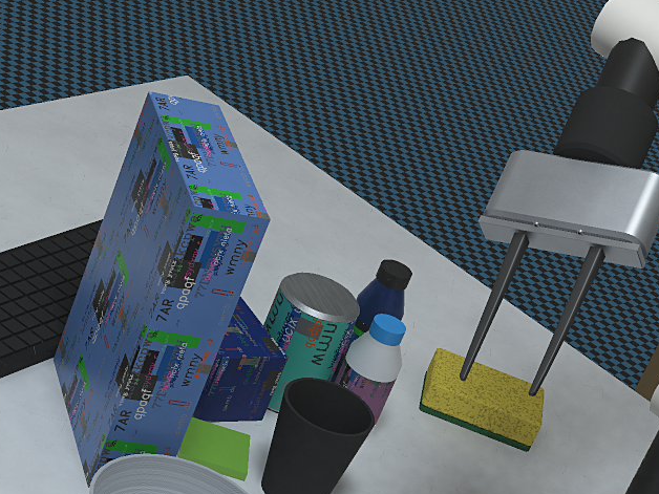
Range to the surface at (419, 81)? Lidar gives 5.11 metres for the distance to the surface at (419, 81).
5.11 metres
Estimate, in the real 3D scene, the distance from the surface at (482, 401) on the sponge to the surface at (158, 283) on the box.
0.46 metres
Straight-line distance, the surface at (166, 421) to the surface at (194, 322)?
0.09 metres
